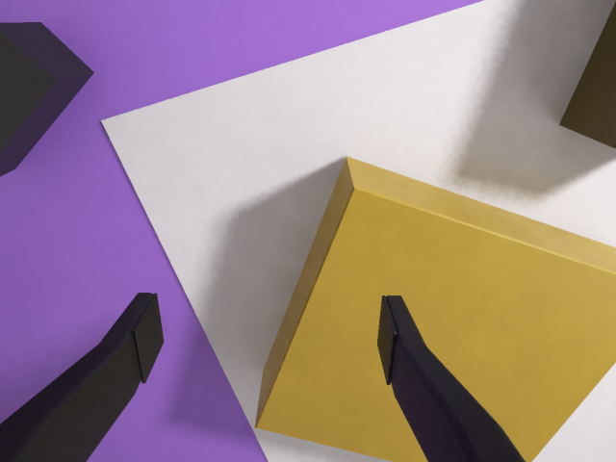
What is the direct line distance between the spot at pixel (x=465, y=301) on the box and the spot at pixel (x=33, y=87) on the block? Between the spot at pixel (x=465, y=301) on the box and the spot at pixel (x=33, y=87) on the block, the distance is 19.7 cm.
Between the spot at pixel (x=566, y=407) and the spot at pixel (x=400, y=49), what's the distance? Going straight from the spot at pixel (x=566, y=407) to the spot at pixel (x=400, y=49) covers 19.3 cm.
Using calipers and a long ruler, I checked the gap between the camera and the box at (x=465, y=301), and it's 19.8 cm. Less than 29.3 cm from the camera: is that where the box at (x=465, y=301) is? yes
